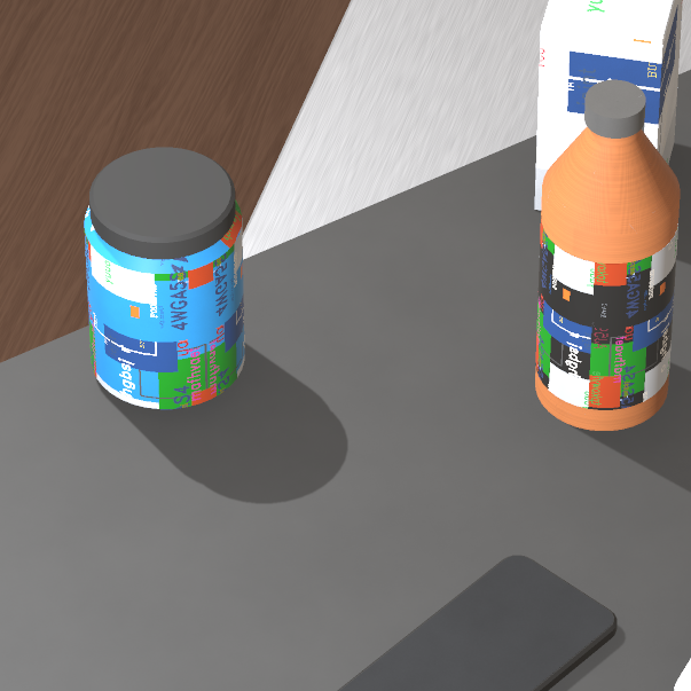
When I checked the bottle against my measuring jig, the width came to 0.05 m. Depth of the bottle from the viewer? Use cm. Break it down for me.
Actual size ≈ 5.0 cm (as stated)
Endpoints: (540, 251), (675, 259)
Size in pixels = sqrt((675 - 540)^2 + (259 - 251)^2) = 135 px
Focal length ≈ 4640 px
Depth = focal length * actual size / size in pixels = 4640 * 5.0 / 135 = 171.9 cm
